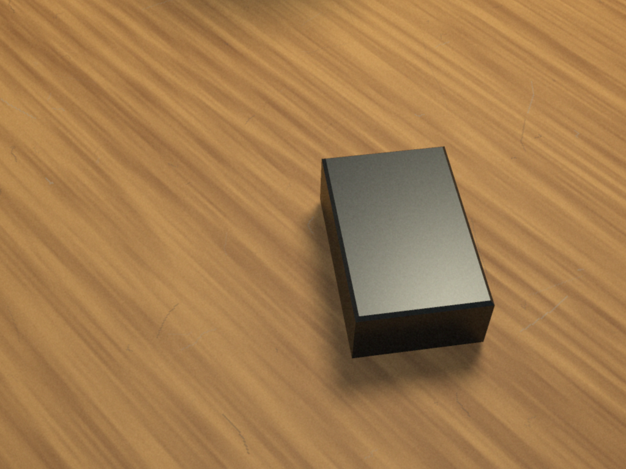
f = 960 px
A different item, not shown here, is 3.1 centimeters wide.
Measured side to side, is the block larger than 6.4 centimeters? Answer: No
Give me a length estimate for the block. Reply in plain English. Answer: The overall length of the block works out to 6.1 centimeters.
